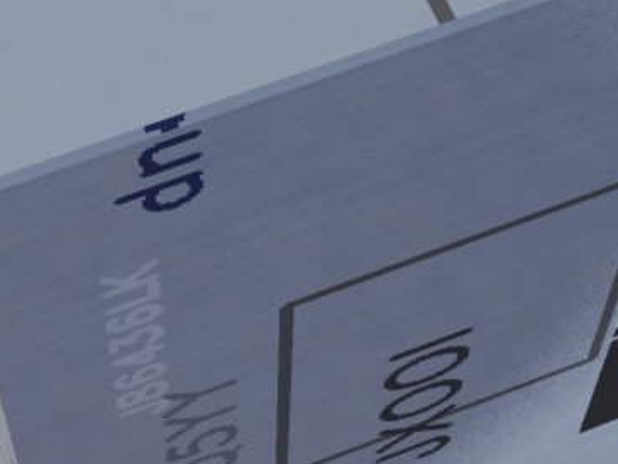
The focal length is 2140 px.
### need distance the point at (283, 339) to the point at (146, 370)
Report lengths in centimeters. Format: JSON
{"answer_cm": 1.6}

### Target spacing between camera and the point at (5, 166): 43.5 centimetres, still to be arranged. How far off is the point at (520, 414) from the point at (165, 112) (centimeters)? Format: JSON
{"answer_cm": 11.1}

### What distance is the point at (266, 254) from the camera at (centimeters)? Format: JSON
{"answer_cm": 20.6}

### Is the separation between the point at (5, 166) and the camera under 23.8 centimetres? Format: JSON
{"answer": true}

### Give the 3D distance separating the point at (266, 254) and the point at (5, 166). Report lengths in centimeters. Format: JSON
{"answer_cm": 3.8}

